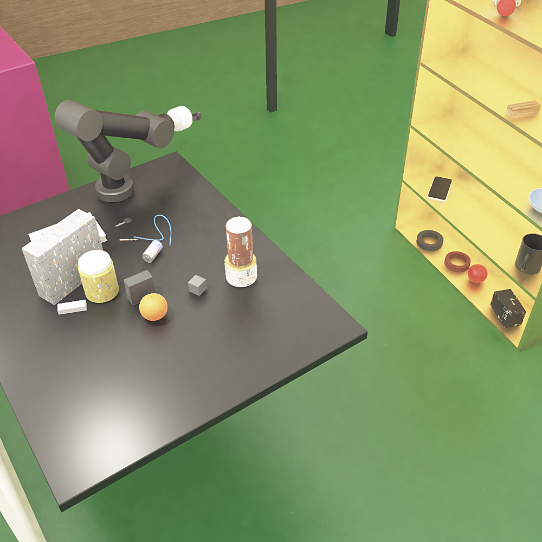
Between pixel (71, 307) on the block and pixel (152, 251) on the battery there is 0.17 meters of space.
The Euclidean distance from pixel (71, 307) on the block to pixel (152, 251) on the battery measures 0.17 meters.
